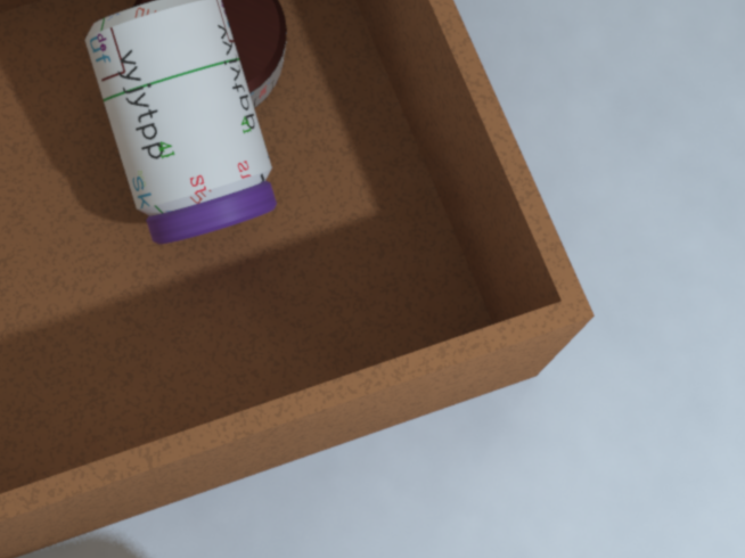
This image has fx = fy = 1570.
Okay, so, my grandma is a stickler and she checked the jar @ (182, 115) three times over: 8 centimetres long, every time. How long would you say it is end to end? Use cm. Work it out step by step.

True span ≈ 8.0 cm (your figure)
So the length is 8.0 cm.
